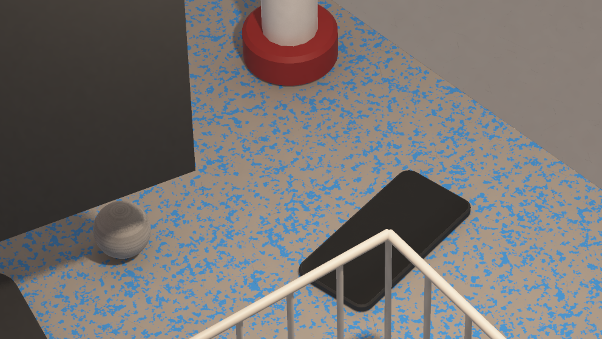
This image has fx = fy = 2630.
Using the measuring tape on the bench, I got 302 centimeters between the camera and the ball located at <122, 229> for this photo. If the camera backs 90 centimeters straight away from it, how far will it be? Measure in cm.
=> 392 centimeters
